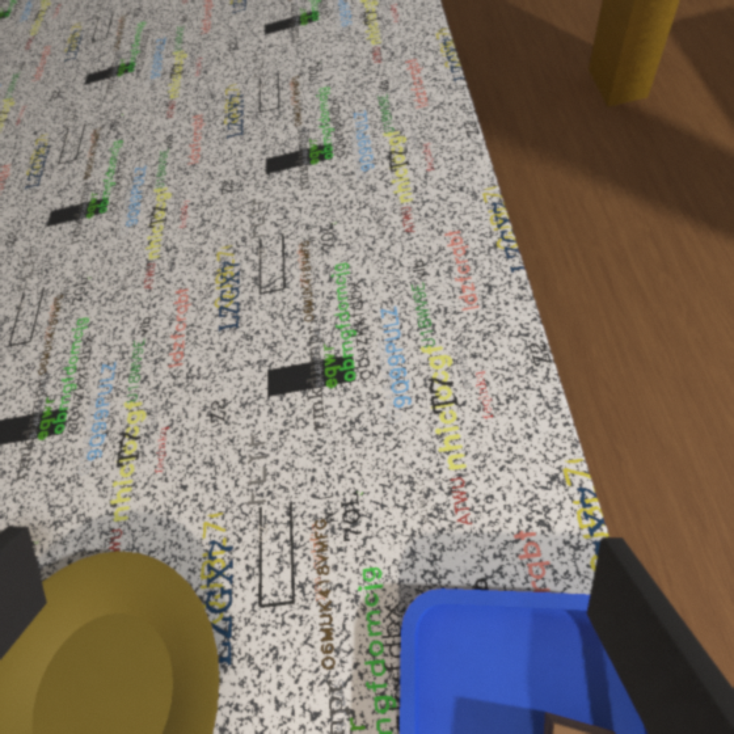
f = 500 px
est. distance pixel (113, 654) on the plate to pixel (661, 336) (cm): 109
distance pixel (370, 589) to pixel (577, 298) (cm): 100
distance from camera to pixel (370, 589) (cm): 27
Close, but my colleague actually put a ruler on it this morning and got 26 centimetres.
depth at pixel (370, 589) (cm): 26
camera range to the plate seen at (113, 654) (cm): 27
